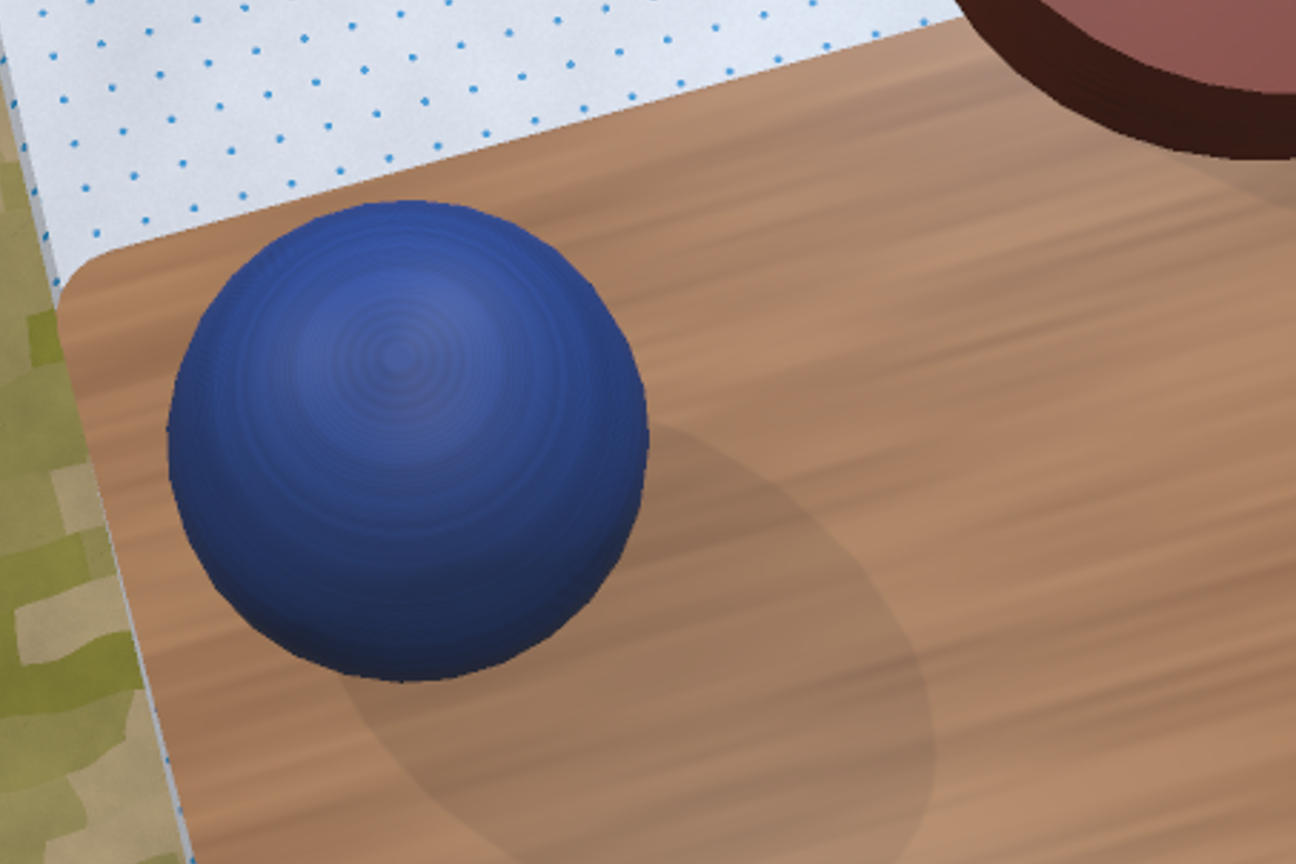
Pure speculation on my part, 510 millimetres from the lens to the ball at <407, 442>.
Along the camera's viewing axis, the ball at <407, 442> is 364 millimetres out.
